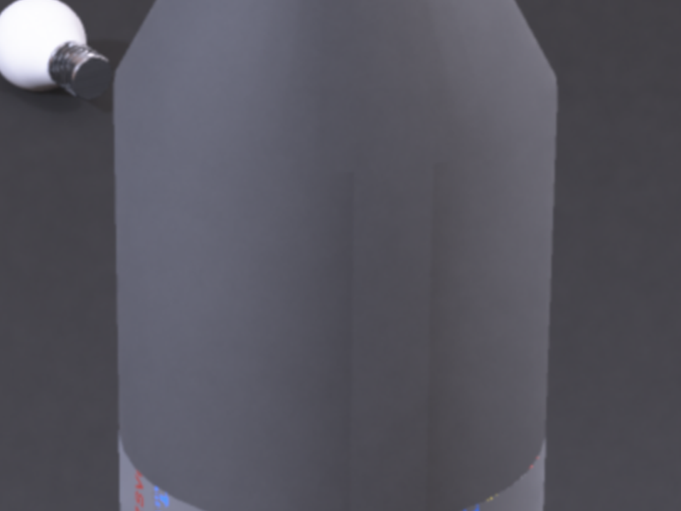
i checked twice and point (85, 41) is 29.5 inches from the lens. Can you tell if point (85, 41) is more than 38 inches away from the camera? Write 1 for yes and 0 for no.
0
